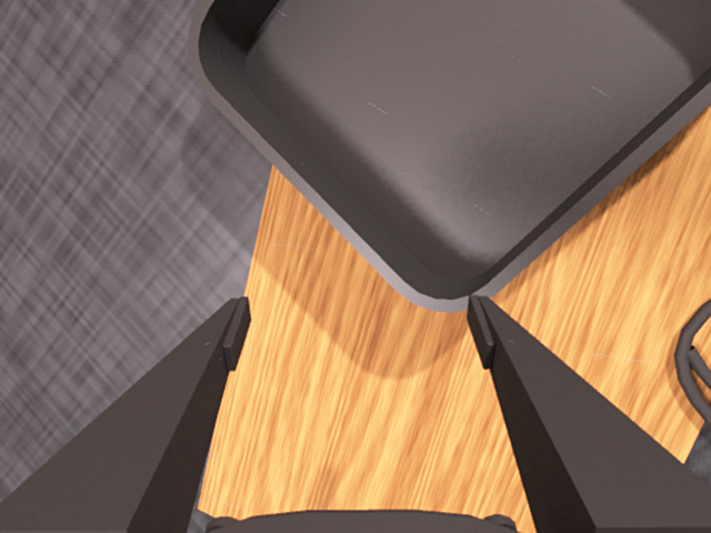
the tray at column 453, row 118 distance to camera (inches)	9.4
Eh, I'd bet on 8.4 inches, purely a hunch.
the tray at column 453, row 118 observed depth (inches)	9.4
